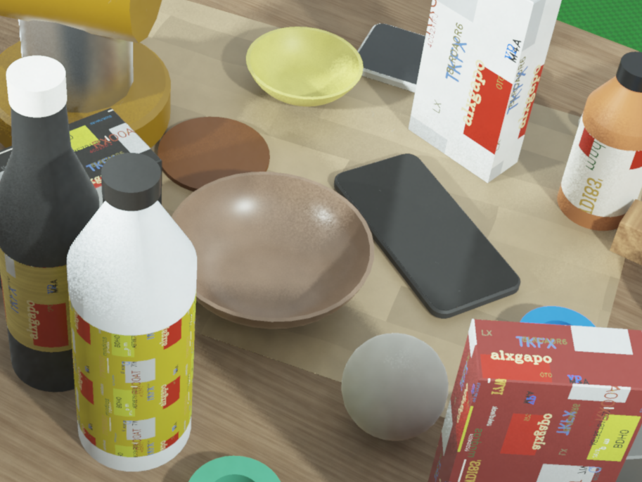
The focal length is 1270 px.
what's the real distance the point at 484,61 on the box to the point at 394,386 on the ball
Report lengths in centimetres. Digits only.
28.3
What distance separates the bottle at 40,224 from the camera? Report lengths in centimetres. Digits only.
70.6
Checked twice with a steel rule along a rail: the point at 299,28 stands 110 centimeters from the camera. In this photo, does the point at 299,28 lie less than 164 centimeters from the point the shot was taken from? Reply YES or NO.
YES.
